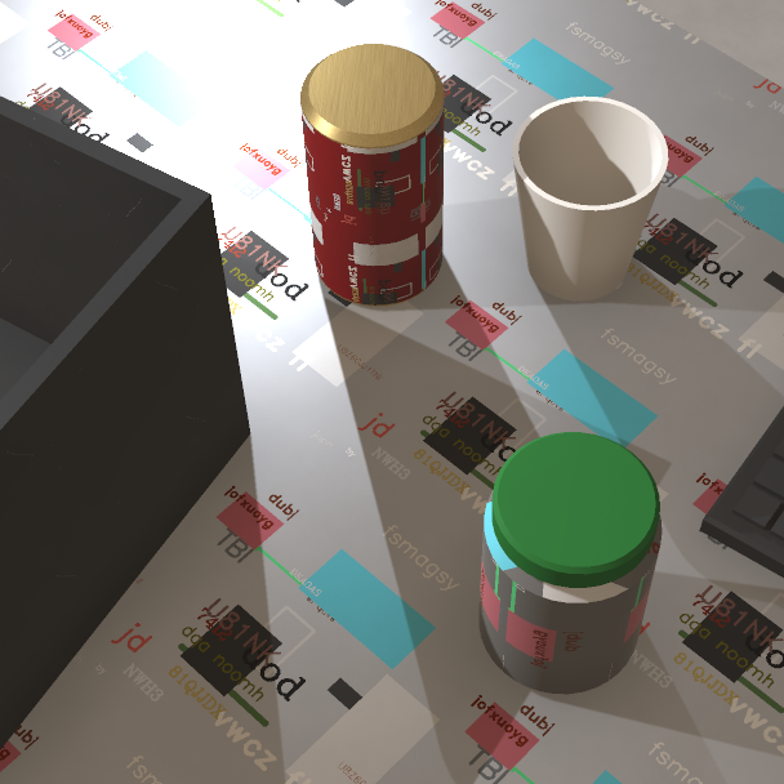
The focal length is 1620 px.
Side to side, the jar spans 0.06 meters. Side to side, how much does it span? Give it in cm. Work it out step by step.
Actual size = 6.0 cm (from the question)
So the width is 6.0 cm.
